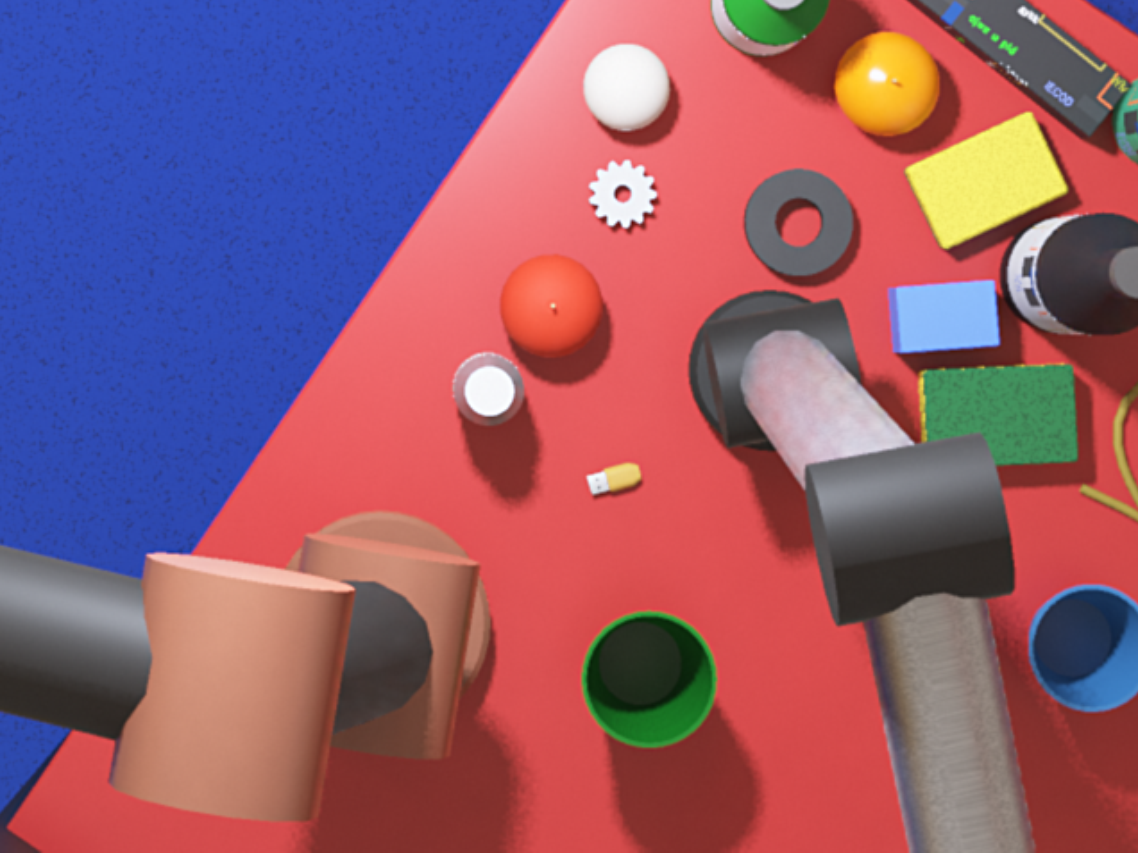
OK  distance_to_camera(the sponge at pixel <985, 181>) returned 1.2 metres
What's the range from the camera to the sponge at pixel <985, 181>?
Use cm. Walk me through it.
Distance from the camera = 120.0 cm, as given
No estimate is needed, so the answer is 120.0 cm.
